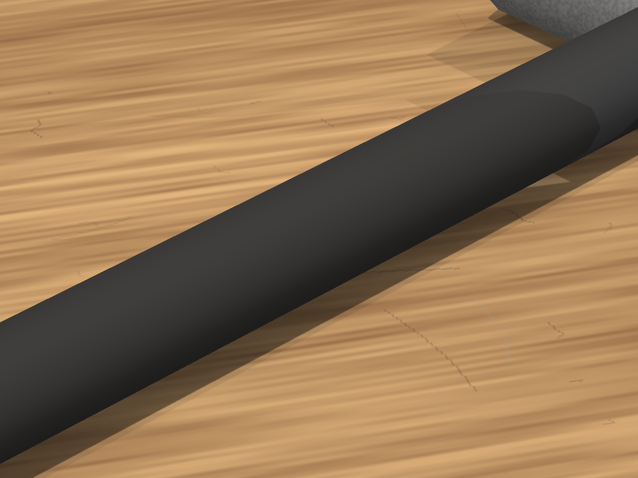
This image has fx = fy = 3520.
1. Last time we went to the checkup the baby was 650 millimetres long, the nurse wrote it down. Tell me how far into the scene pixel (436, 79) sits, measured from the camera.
832 millimetres
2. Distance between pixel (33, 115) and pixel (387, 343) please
124 millimetres
